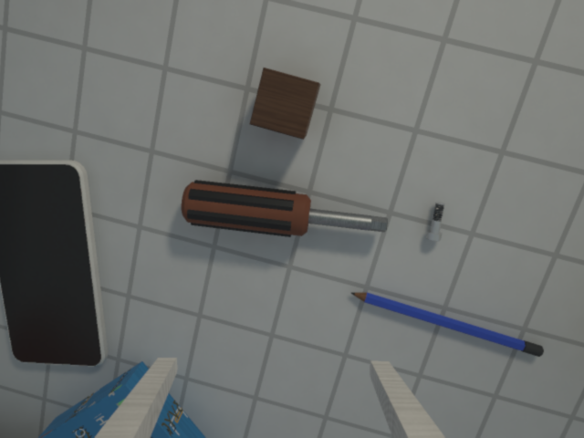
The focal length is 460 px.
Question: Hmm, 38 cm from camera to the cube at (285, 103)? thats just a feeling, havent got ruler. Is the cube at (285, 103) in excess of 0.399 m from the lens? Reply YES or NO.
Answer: NO

